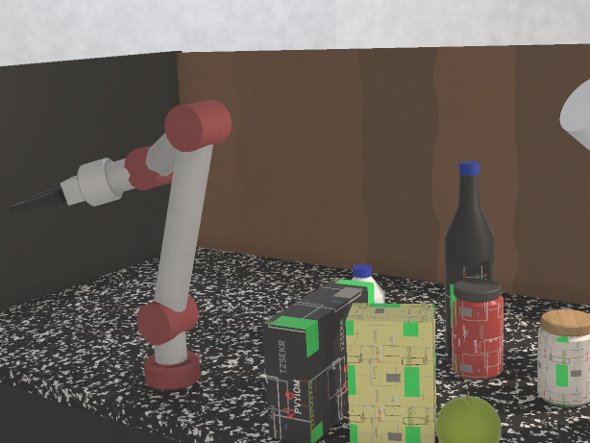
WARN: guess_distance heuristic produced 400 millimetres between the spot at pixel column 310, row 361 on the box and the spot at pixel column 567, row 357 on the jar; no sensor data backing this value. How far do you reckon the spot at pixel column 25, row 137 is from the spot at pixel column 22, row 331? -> About 384 millimetres.
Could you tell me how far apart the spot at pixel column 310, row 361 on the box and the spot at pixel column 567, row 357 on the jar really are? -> About 346 millimetres.
